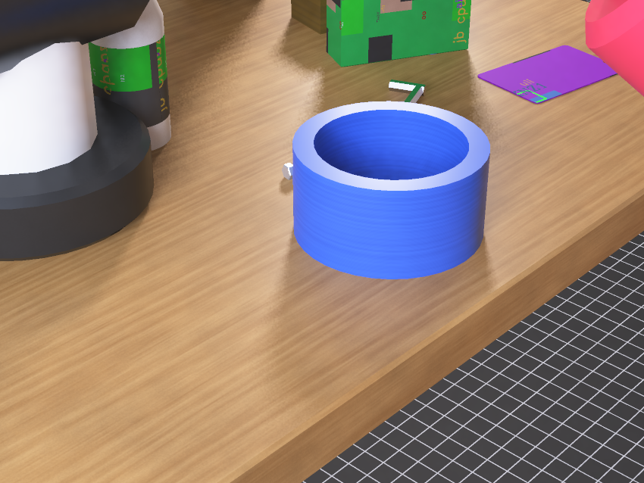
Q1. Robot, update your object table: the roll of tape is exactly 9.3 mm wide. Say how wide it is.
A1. It looks closer to 9.3 centimeters, so I'd double-check that 9.3 mm.

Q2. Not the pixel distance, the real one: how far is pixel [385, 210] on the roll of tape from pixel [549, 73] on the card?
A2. Approximately 27.1 centimeters

